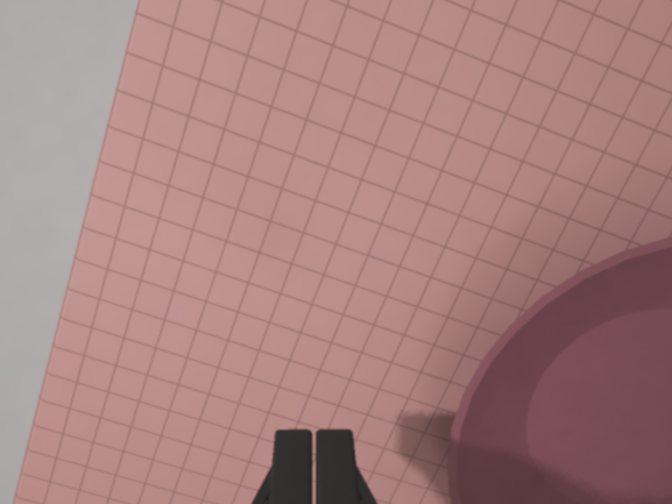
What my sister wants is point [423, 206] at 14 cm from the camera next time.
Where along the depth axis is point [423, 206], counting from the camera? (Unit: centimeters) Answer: 19.7
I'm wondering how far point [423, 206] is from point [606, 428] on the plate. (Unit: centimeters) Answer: 10.6
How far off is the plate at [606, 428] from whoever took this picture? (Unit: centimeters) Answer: 22.1
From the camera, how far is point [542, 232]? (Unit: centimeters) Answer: 20.1
